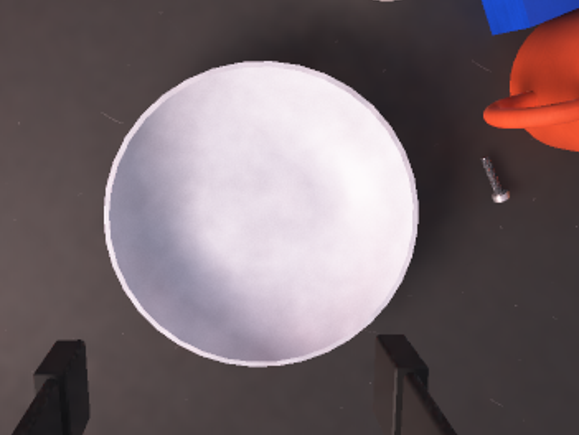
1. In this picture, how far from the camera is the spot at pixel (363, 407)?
38.6 cm
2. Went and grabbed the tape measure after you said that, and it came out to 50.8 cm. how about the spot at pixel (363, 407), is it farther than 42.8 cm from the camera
yes
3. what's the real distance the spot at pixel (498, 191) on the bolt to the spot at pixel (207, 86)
25.1 cm
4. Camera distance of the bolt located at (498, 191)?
46.3 cm
